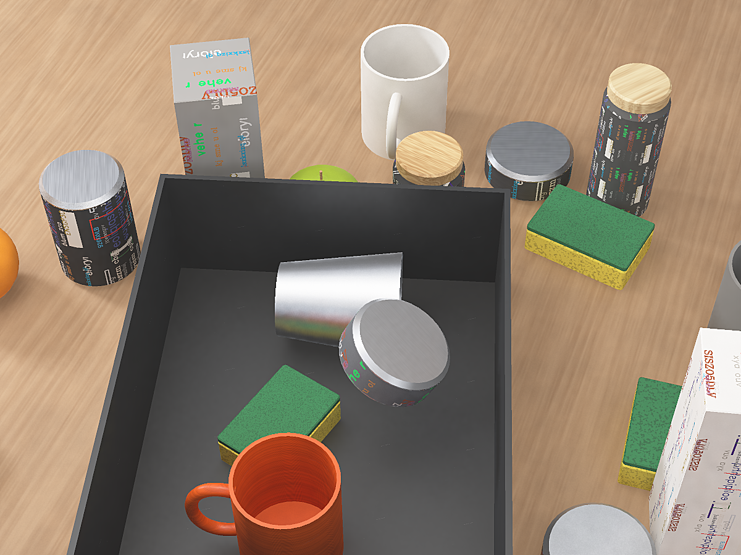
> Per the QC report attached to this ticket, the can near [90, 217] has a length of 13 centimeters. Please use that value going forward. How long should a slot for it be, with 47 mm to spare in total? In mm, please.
Going by the figure you gave, it's 177 mm.
